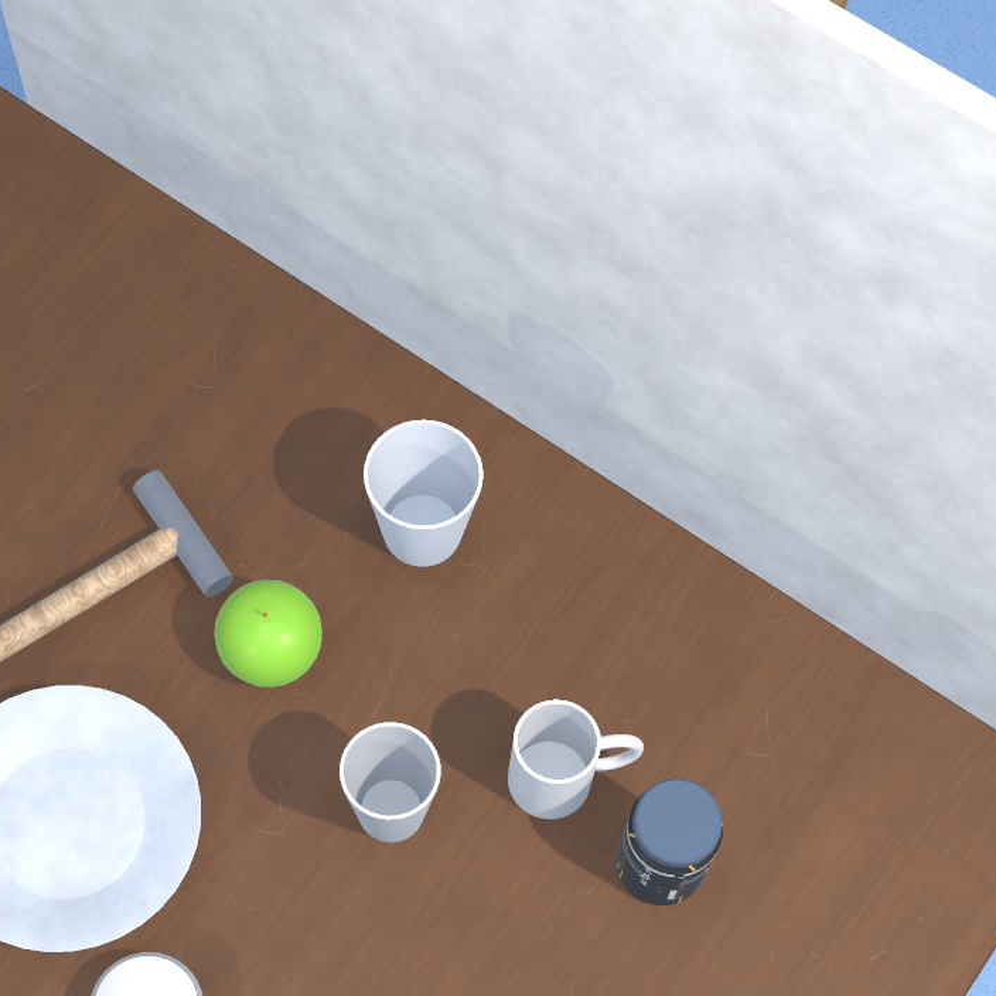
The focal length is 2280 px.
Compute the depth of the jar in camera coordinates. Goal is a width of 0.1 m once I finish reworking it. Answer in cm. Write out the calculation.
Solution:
Physical size ≈ 6.6 cm
Edge pixels: (627, 821), (711, 863)
Apparent size = √((711 − 627)² + (863 − 821)²) = 94 px
Depth = focal length × physical size ÷ apparent size = 2280 × 6.6 ÷ 94 = 160.1 cm
